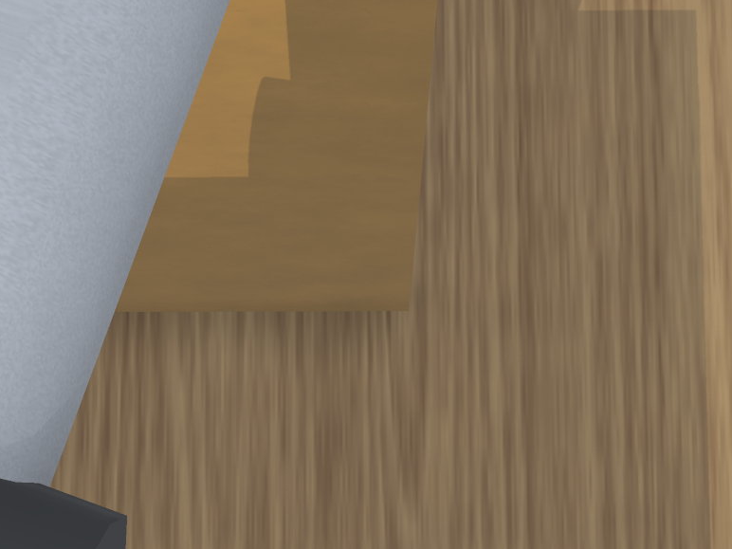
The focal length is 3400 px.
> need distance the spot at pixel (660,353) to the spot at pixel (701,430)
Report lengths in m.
Approximately 0.06 metres.
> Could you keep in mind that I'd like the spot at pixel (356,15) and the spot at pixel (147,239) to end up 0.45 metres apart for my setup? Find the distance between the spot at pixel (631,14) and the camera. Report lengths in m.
Roughly 2.28 metres from the viewpoint.
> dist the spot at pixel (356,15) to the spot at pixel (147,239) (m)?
Roughly 0.47 metres.
